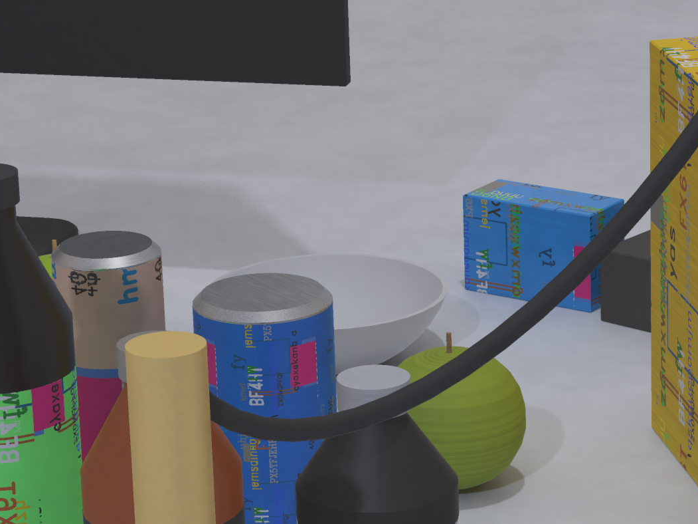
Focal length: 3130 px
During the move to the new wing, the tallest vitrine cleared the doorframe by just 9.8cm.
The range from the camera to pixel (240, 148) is 216.6cm.
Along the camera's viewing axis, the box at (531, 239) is 181.3cm out.
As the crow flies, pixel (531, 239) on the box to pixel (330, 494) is 57.4cm.
